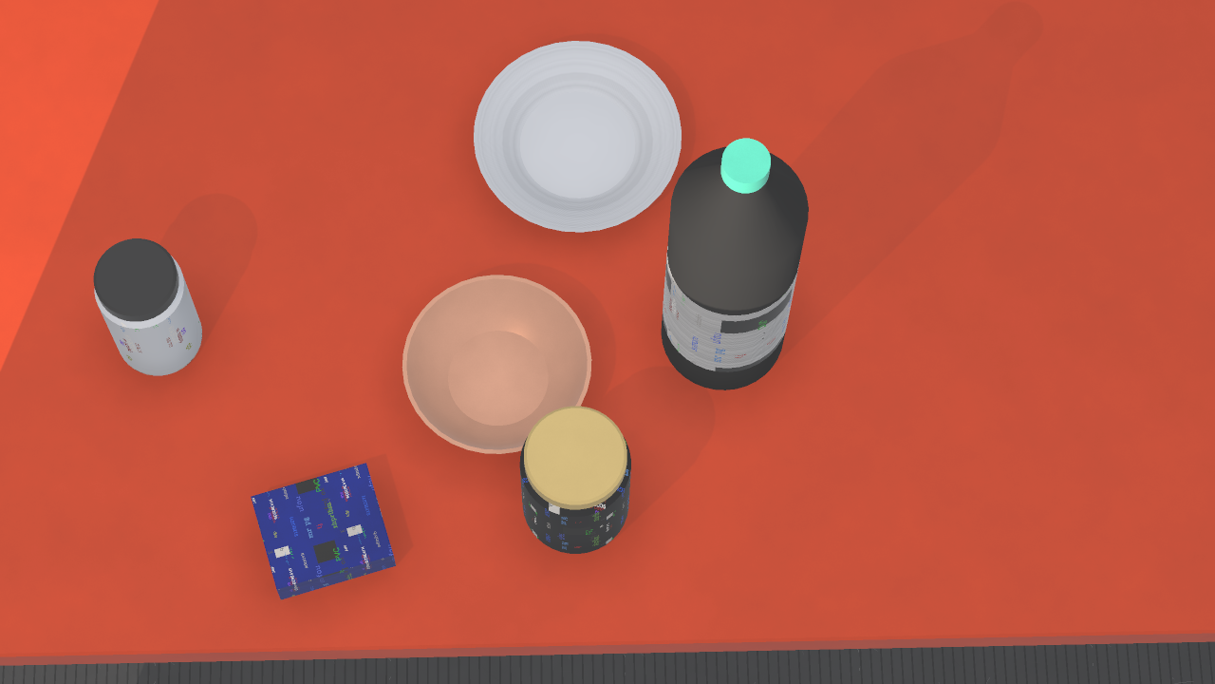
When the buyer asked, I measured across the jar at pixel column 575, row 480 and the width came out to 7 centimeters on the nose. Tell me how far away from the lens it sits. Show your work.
Physical size = 7.0 cm (your figure)
Endpoints: (521, 479), (629, 479)
Apparent size = 629 - 521 = 108 px
Focal length ≈ 2850 px
Depth = focal length × physical size / apparent size = 2850 × 7.0 / 108 = 184.7 cm
